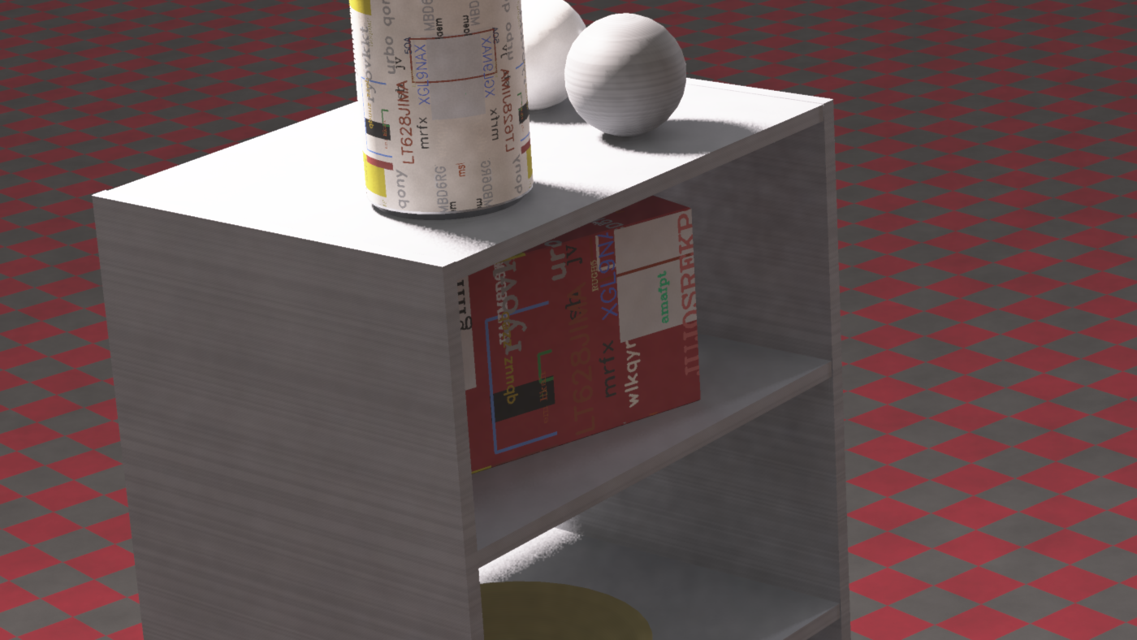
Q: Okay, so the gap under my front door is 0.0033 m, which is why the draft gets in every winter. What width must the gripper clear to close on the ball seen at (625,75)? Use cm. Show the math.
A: Depth ≈ 141.3 cm
Edge pixels: (564, 75), (685, 75)
Size in the image = 685 - 564 = 121 px
Focal length ≈ 3070 px
Actual size = depth · size in the image / focal length = 141.3 · 121 / 3070 = 5.6 cm
